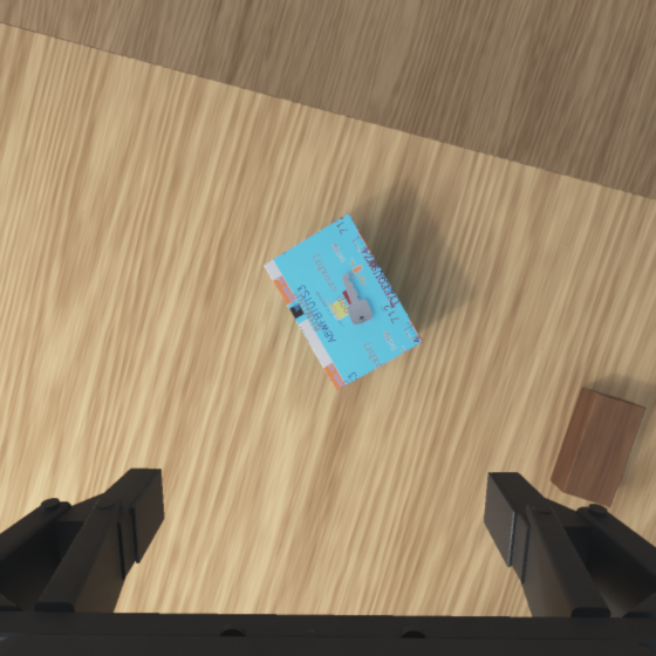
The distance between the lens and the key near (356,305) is 415 mm.
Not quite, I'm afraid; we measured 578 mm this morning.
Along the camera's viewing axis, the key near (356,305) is 578 mm out.
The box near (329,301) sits 586 mm from the camera.
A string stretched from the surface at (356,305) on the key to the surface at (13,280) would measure 558 mm.
